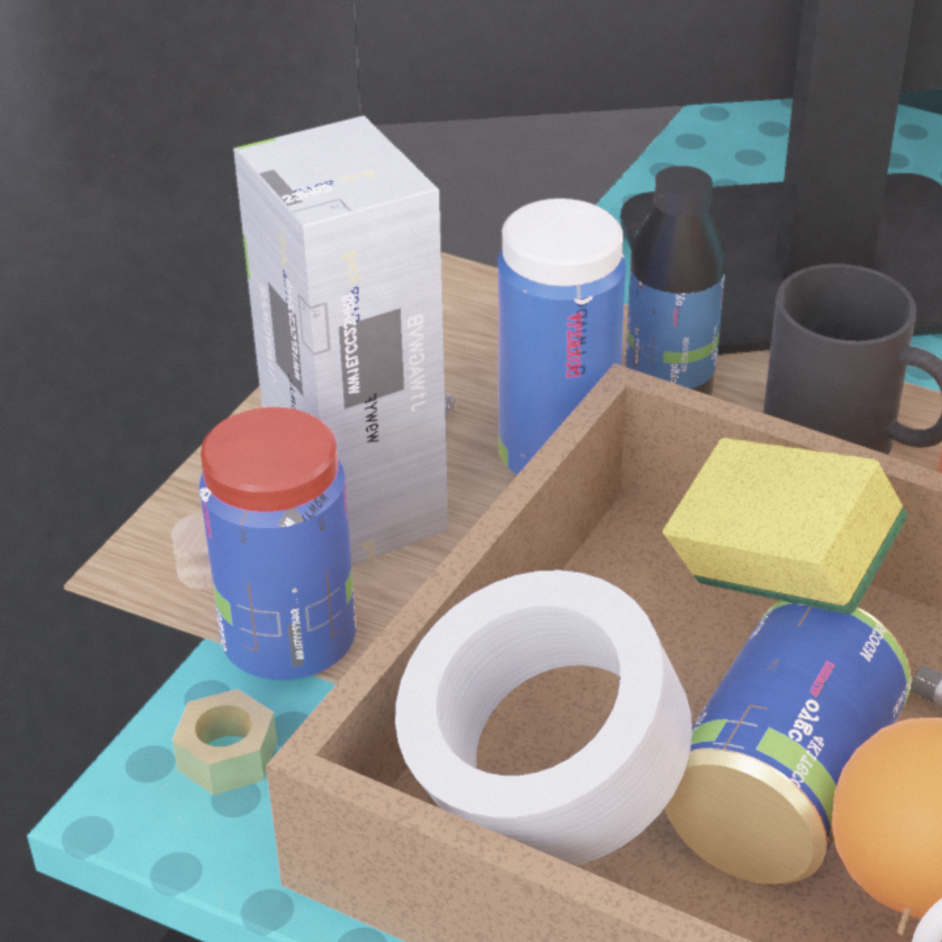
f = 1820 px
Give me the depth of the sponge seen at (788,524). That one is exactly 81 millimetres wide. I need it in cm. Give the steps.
Actual span = 8.1 cm (from the question)
Endpoints: (769, 598), (800, 449)
Span in the image = sqrt((800 - 769)^2 + (598 - 449)^2) = 152 px
Distance = focal length * actual span / span in the image = 1820 * 8.1 / 152 = 97.0 cm
